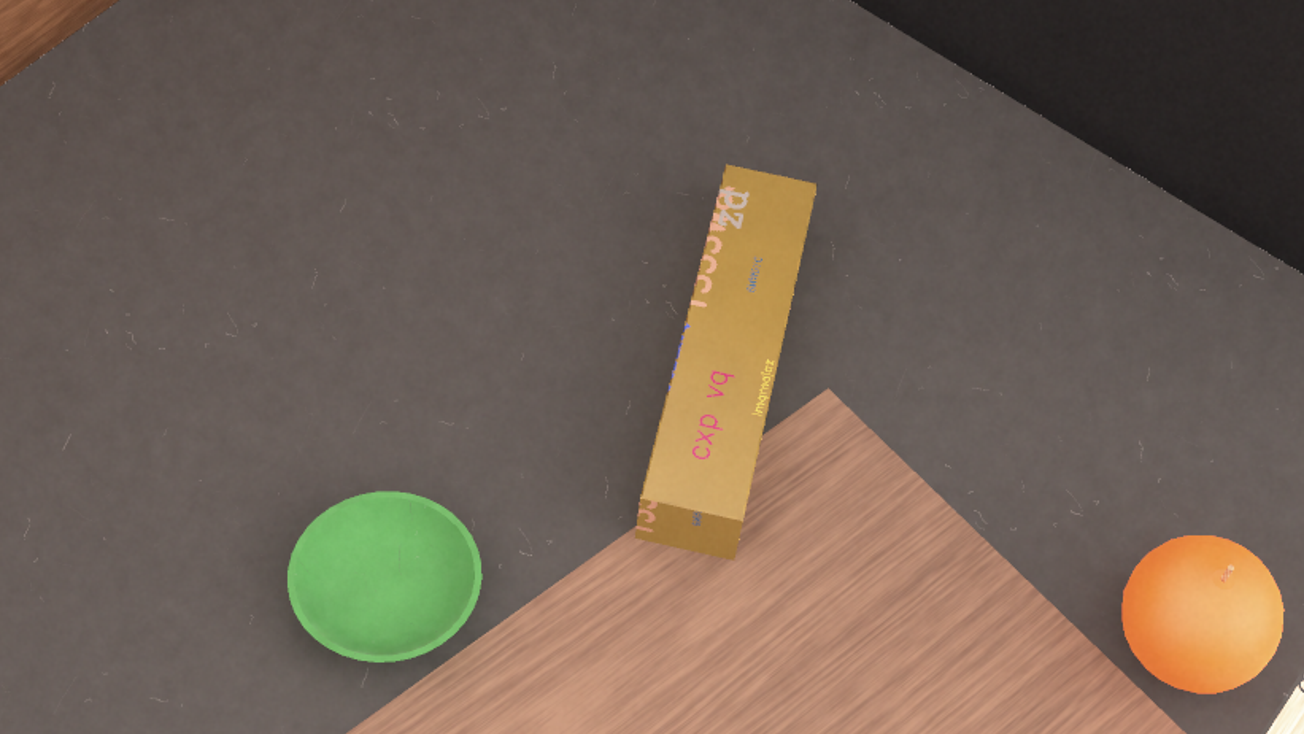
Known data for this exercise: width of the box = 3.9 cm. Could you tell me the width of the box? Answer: 3.9 cm.
